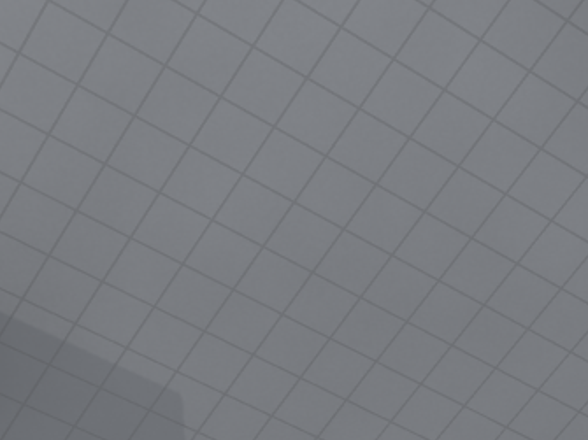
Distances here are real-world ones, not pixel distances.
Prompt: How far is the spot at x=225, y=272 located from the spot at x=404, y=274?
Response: ~33mm.

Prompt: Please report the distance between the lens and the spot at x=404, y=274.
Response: ~234mm.

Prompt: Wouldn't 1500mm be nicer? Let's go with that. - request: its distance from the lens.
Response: ~234mm.

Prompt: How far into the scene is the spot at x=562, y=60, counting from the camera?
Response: ~215mm.

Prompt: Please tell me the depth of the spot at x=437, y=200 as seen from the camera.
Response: ~227mm.

